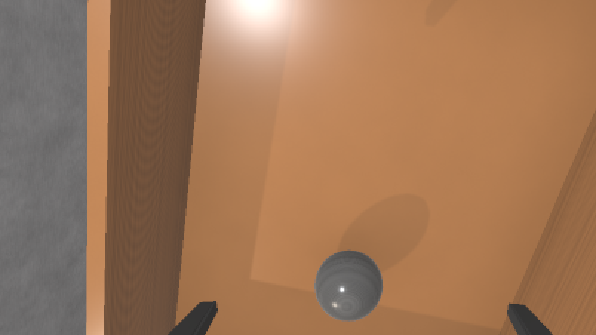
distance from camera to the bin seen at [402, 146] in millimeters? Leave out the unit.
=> 204
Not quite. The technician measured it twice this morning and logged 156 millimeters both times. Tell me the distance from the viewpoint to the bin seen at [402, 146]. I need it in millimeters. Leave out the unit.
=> 156
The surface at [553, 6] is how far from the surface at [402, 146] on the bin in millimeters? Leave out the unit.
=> 80
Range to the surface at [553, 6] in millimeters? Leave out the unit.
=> 128
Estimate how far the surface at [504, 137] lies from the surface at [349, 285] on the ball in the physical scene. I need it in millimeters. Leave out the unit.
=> 91
